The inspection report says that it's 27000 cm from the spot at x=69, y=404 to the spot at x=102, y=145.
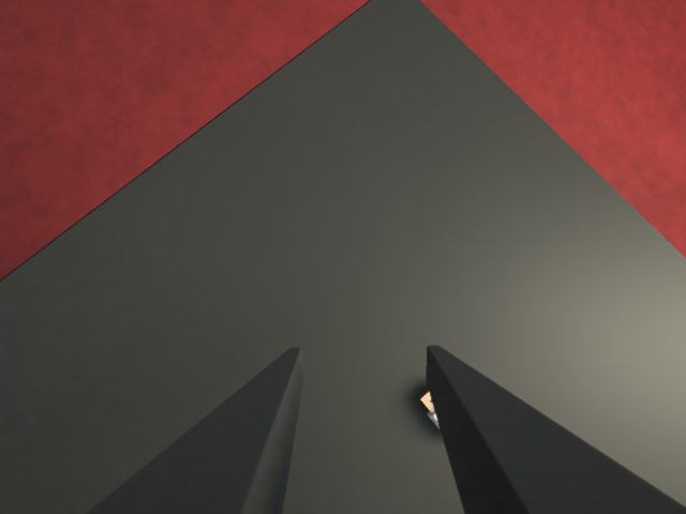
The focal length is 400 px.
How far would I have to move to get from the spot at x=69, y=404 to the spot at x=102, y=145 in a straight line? That 27000 cm doesn't fit this picture. I'd estimate 115.4 cm.
